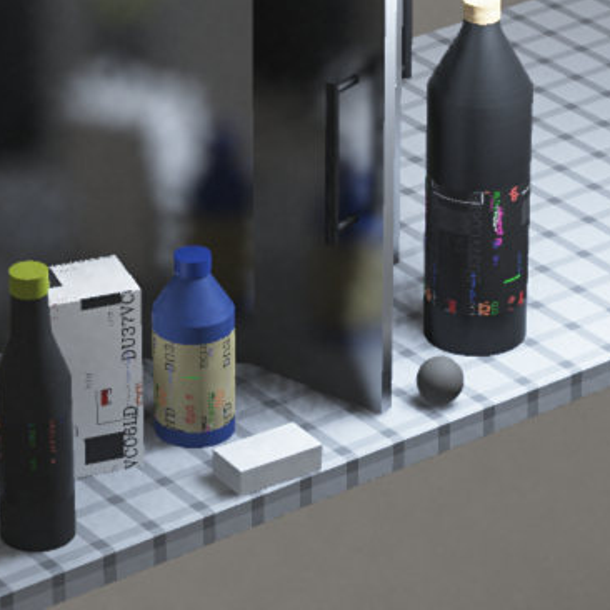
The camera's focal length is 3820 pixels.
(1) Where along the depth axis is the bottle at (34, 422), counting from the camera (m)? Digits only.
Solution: 2.91
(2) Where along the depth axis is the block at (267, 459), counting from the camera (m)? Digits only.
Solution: 3.03
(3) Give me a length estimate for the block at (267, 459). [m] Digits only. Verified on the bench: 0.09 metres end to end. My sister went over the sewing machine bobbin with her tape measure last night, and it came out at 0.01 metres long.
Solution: 0.09
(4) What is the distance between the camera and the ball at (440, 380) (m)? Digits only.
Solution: 3.24
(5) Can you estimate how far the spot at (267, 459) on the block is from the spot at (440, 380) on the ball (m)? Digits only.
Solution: 0.19
